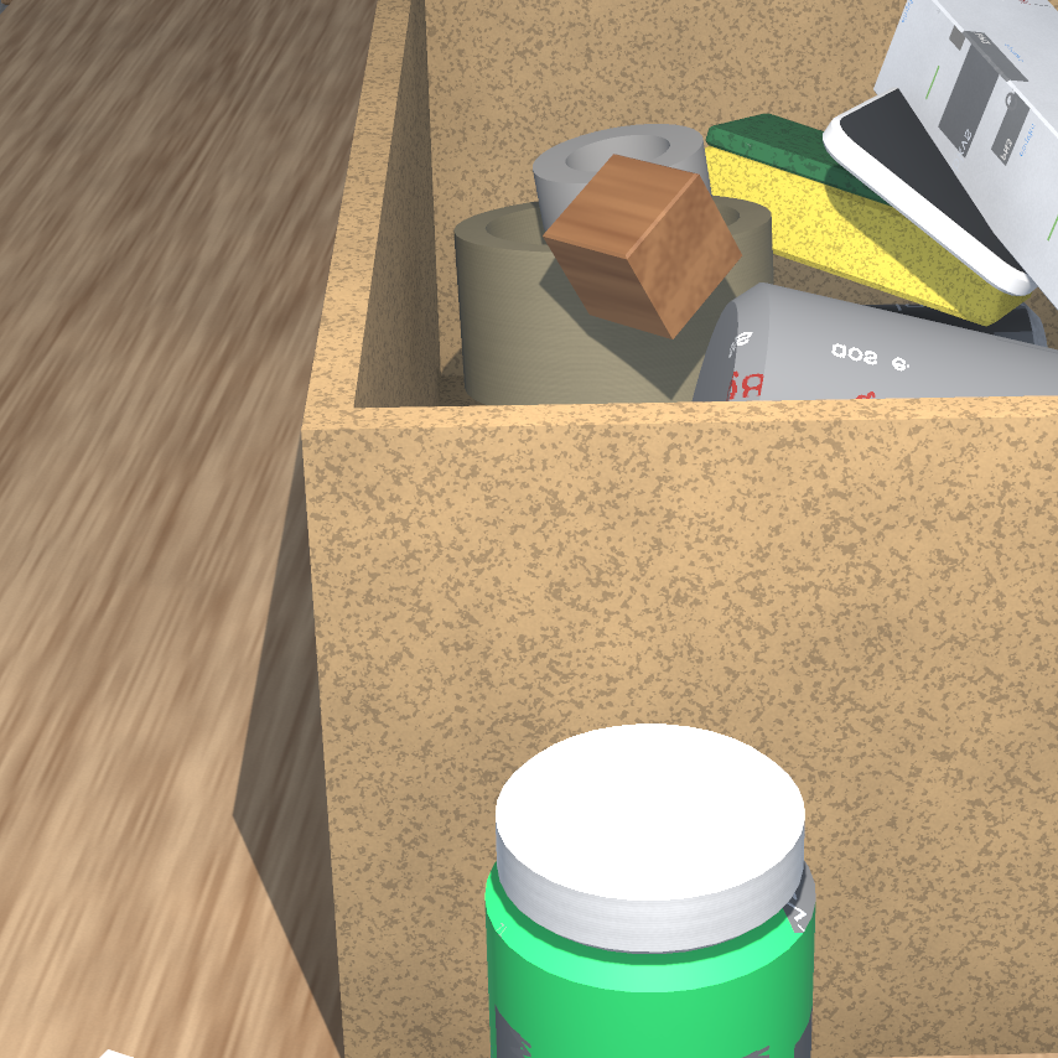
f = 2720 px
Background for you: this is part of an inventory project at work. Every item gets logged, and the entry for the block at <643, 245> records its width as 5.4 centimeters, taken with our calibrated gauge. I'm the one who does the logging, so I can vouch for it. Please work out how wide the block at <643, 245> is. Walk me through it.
Real size = 5.4 cm (as stated)
No estimate is needed, so the answer is 5.4 cm.
